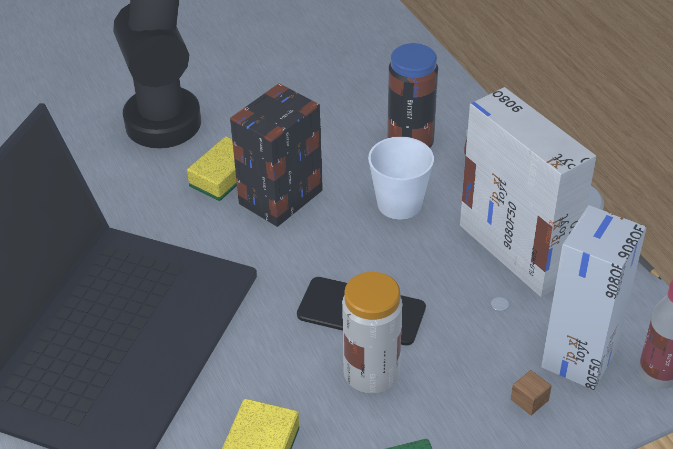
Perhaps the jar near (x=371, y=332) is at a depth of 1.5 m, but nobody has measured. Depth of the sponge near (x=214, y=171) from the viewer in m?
Looks like 1.58 m.

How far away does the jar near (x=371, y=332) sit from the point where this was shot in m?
The depth is 1.27 m.

